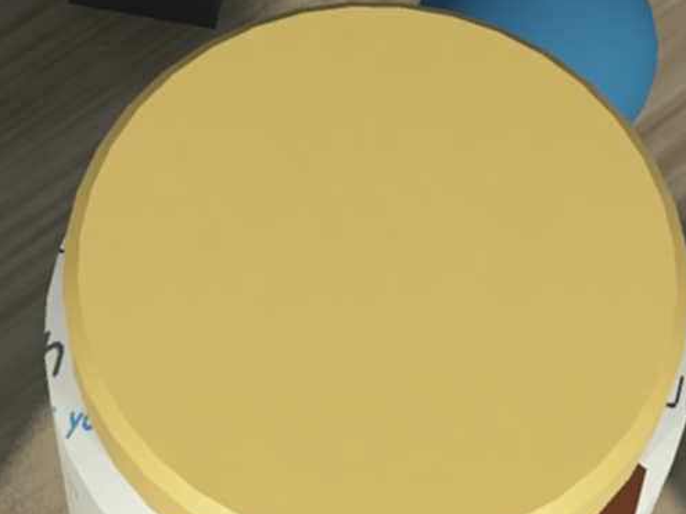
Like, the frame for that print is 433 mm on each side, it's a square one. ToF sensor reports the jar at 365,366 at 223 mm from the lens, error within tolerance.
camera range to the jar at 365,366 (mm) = 223
